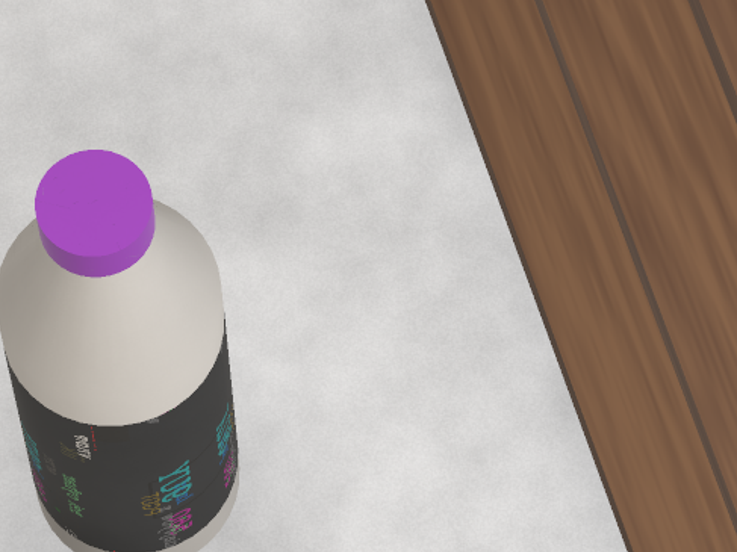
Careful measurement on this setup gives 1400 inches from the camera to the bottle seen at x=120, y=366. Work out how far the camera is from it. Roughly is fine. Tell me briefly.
About 45 inches, going by the photo. Is 1400 inches a typo?
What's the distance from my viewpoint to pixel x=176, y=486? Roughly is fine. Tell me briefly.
Roughly 48 inches from the viewpoint.
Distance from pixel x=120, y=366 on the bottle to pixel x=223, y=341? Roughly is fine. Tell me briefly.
The distance is about 2 inches.
